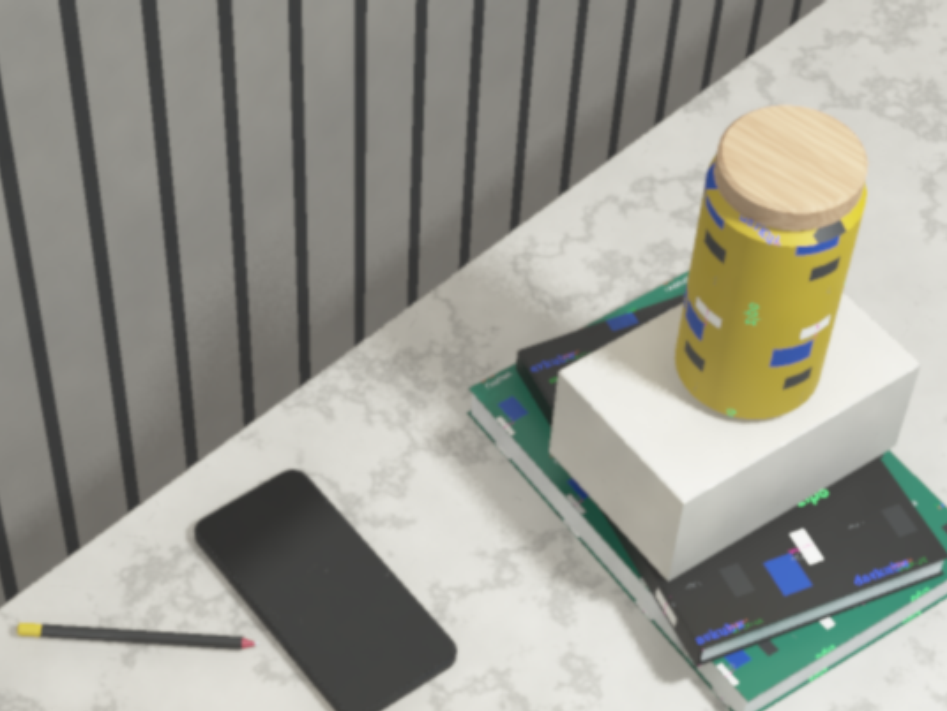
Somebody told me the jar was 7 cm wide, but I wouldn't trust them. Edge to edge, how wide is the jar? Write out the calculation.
Depth ≈ 101.5 cm
Endpoints: (694, 243), (845, 281)
Apparent size = sqrt((845 - 694)^2 + (281 - 243)^2) = 156 px
Focal length ≈ 2280 px
Physical size = depth * apparent size / focal length = 101.5 * 156 / 2280 = 6.9 cm
